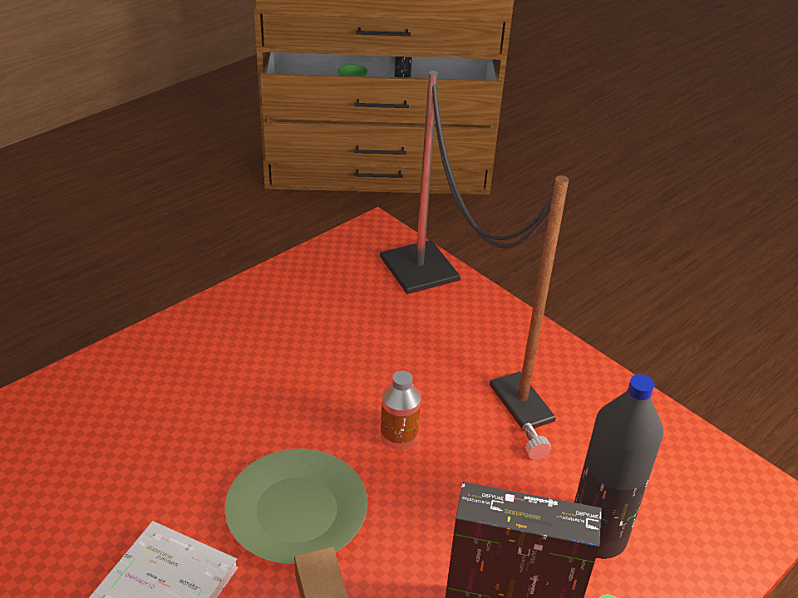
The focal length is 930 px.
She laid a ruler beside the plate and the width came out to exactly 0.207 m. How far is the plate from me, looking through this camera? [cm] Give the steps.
Actual span ≈ 20.7 cm (your figure)
Opposite edges: (227, 523), (363, 485)
Span in pixels = sqrt((363 - 227)^2 + (523 - 485)^2) = 141 px
Depth = focal length * actual span / span in pixels = 930 * 20.7 / 141 = 136.5 cm
